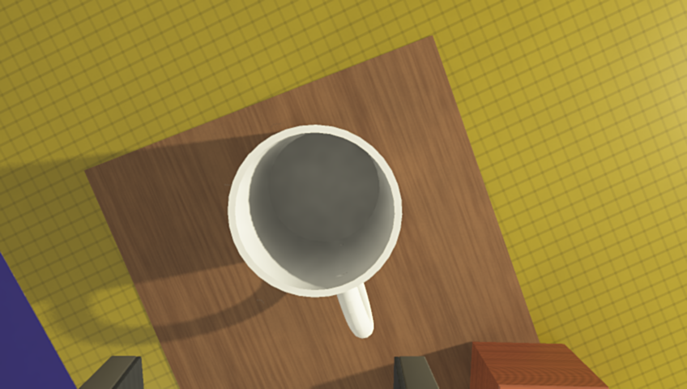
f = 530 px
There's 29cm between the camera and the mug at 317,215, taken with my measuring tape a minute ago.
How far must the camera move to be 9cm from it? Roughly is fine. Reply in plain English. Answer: That would be 20cm.
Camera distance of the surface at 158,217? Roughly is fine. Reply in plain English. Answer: The depth is 29cm.
